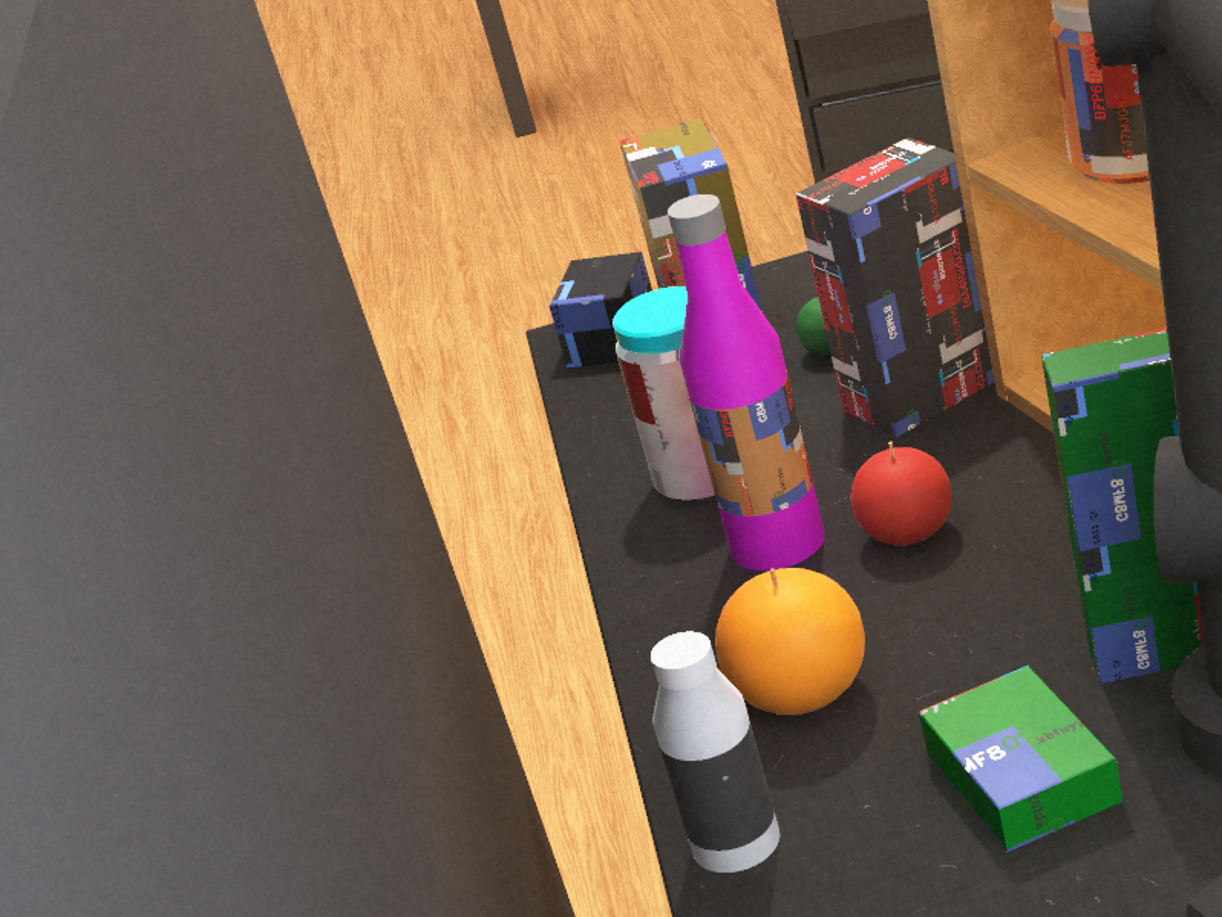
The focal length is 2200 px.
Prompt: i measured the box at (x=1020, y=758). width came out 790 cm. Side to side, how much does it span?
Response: It looks closer to 7.3 cm, so I'd double-check that 790 cm.

